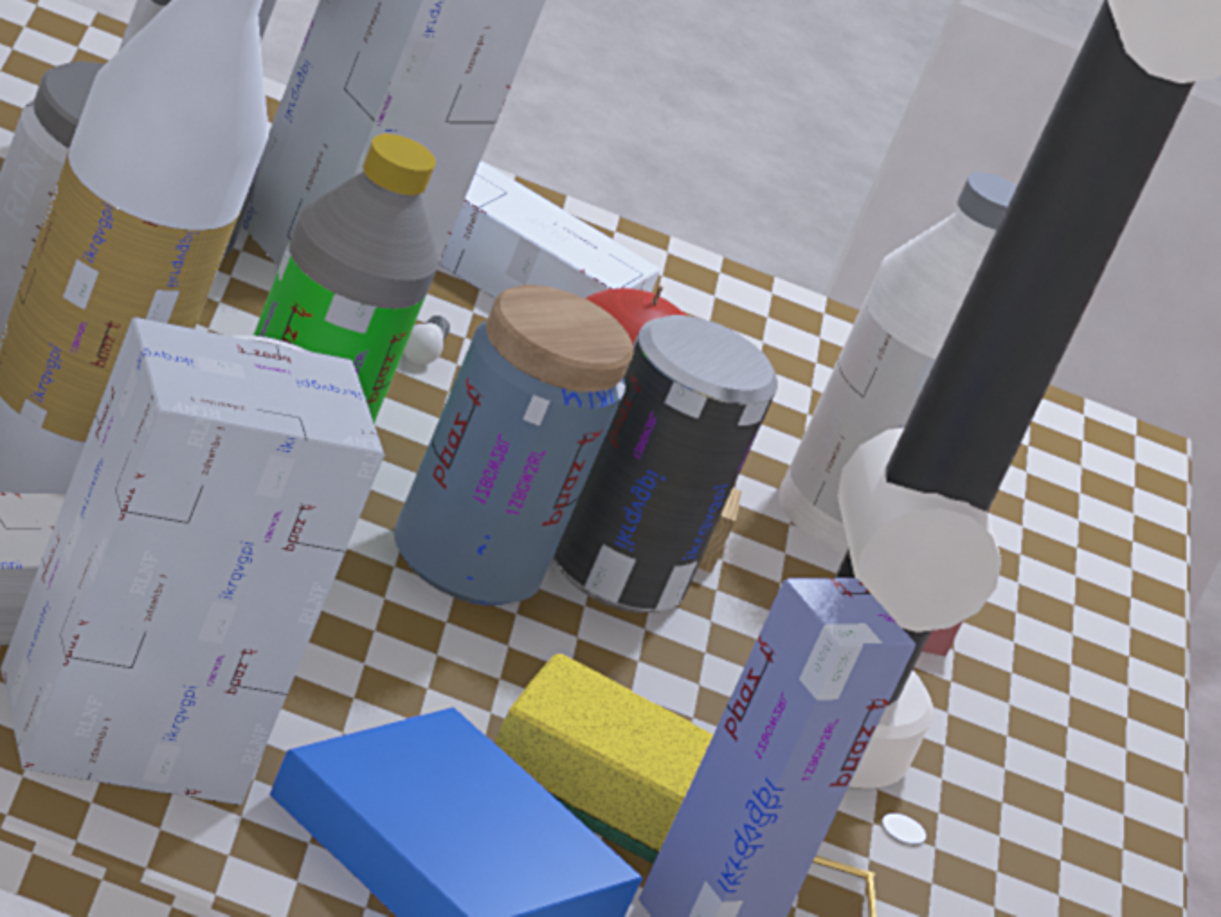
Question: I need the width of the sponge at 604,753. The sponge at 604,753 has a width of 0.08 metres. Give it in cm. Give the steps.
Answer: Real size = 8.0 cm (your figure)
Answer: 8.0 cm
